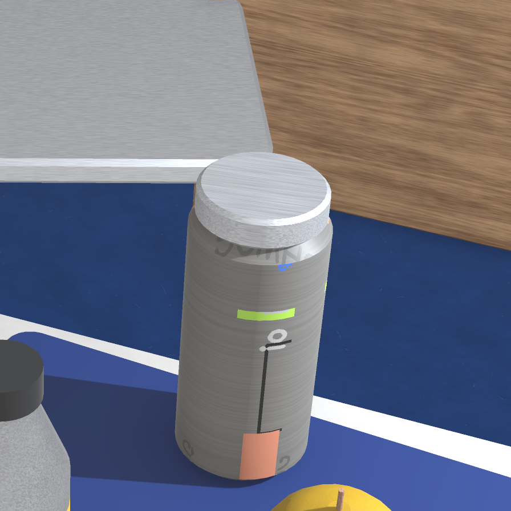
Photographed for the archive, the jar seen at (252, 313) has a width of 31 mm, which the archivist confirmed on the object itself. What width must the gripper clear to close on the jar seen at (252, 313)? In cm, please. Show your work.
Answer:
Real size = 3.1 cm (from the question)
There's nothing to calculate: the width is 3.1 cm.
